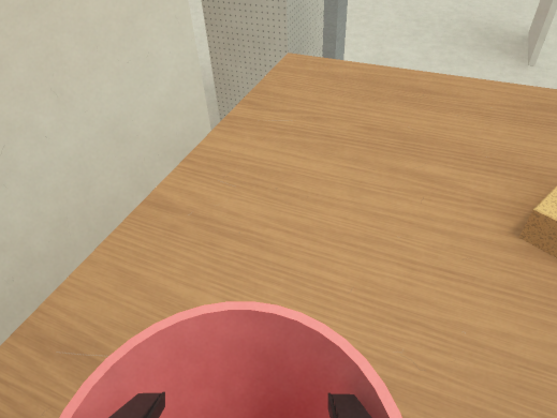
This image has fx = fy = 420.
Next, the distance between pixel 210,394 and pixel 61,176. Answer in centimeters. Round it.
37 centimeters.
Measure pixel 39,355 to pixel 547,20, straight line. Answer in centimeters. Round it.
280 centimeters.
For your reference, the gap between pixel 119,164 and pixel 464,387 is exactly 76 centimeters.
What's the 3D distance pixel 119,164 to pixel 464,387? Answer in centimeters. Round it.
76 centimeters.
